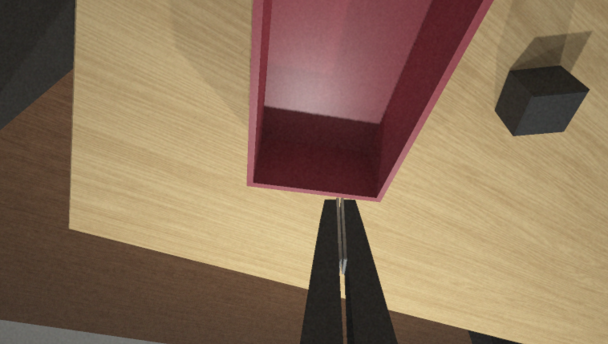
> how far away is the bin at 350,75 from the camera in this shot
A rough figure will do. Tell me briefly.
Approximately 25 cm.
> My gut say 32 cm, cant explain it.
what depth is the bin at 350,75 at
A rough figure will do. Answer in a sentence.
Its depth is about 25 cm.
